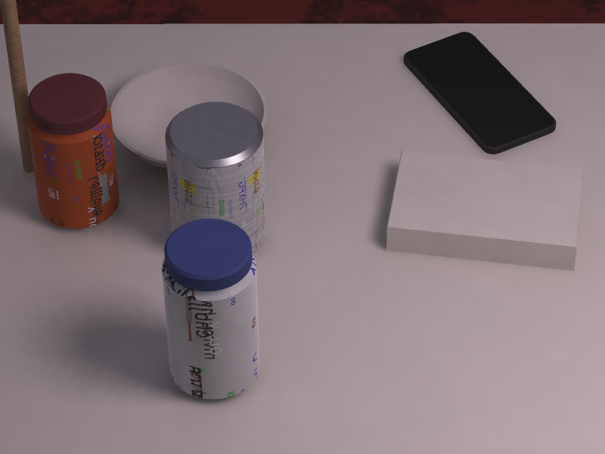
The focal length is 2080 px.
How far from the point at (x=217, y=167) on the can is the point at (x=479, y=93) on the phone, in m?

~0.3 m.

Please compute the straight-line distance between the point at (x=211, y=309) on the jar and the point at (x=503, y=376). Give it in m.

~0.23 m.

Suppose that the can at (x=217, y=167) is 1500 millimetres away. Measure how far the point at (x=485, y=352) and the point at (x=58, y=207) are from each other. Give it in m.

~0.34 m.

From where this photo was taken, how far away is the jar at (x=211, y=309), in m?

~1.41 m.

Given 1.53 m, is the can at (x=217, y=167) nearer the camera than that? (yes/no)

Yes.

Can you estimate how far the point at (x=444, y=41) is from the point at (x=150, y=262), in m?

~0.34 m.

